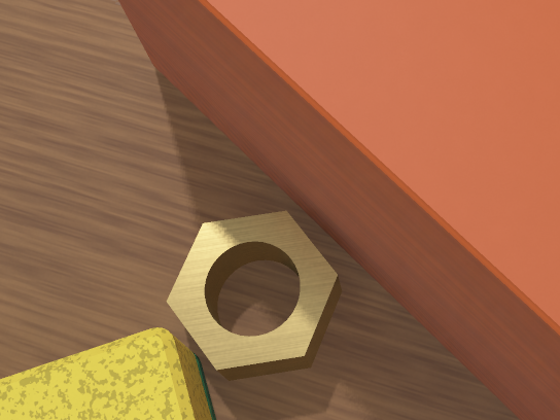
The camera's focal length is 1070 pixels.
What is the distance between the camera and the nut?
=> About 23.8 cm.
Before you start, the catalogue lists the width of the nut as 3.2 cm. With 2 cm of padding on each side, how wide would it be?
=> 7.2 cm.
